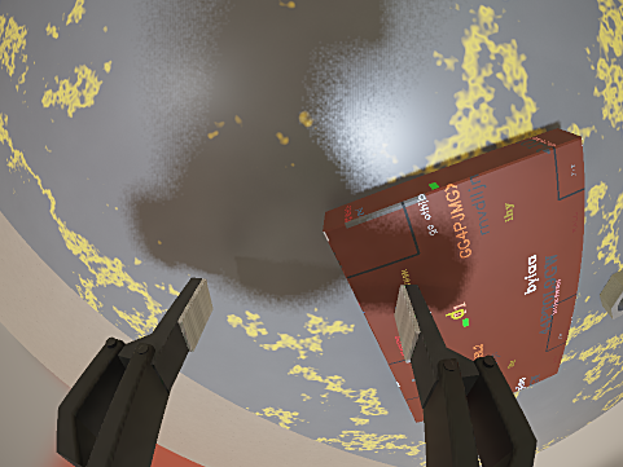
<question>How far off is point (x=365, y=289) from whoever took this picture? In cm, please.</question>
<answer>12.9</answer>
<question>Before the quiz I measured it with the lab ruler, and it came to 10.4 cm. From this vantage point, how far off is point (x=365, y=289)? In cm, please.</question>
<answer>10.4</answer>
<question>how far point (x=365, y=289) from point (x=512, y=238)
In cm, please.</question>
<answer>5.7</answer>
